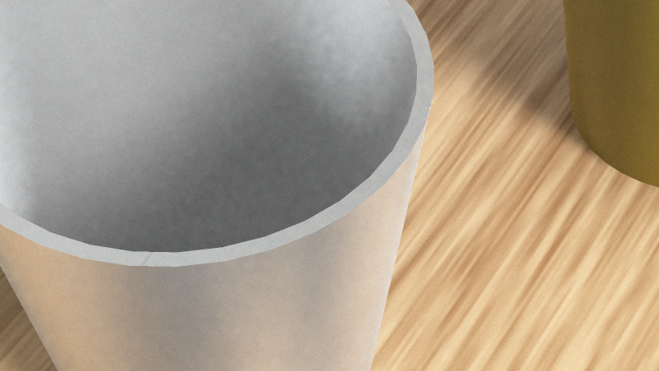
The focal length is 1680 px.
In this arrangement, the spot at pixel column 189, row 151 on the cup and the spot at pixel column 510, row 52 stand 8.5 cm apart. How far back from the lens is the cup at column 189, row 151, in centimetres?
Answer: 28.7 cm
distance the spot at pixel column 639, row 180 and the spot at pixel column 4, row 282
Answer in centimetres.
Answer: 11.9 cm
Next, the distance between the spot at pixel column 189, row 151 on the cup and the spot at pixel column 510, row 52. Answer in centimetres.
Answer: 8.5 cm
